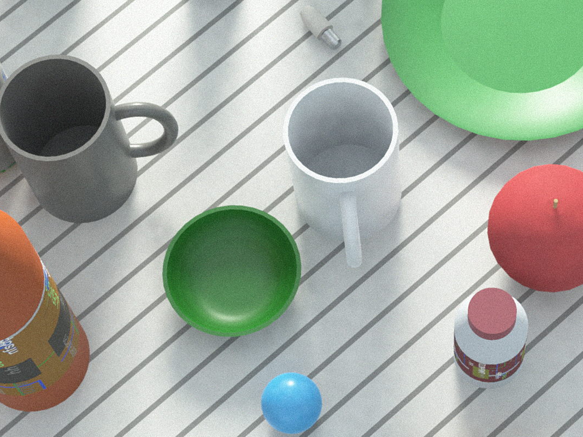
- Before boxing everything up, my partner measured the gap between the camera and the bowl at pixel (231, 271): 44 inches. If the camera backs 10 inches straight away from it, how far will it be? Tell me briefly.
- That comes to 54 inches.
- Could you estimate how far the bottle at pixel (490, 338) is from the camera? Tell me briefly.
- That's 39.9 inches.
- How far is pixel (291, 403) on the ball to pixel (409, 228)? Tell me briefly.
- Straight line: 5.7 inches.
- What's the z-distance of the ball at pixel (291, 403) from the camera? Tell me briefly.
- It's 41.4 inches away.
